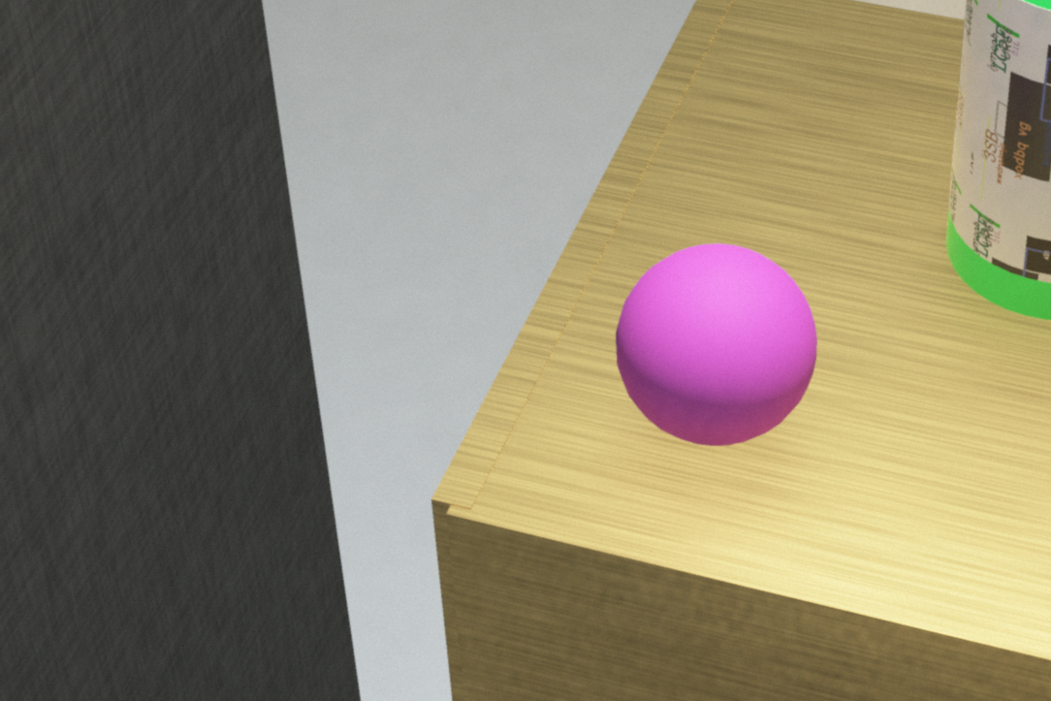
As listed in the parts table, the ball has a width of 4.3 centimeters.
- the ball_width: 4.3 centimeters
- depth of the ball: 54.3 centimeters
